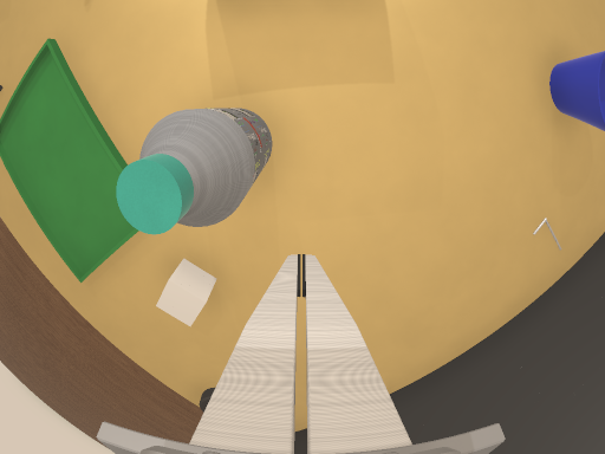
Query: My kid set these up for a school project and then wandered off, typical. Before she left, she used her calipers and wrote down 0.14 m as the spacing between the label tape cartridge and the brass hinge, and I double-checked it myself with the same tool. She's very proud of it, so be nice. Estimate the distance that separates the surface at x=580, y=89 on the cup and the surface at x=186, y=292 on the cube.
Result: 0.43 m.
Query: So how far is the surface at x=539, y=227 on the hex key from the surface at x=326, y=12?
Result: 0.332 m.
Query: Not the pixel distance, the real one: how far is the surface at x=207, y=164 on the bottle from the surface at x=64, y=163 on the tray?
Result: 0.259 m.
